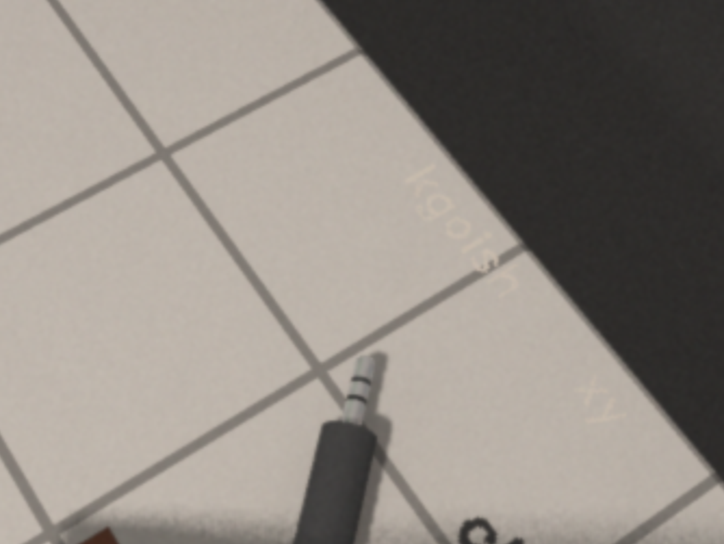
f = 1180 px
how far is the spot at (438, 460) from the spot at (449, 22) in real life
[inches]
49.8
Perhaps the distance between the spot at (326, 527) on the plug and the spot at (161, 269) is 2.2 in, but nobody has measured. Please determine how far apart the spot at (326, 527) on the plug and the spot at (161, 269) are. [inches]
2.3
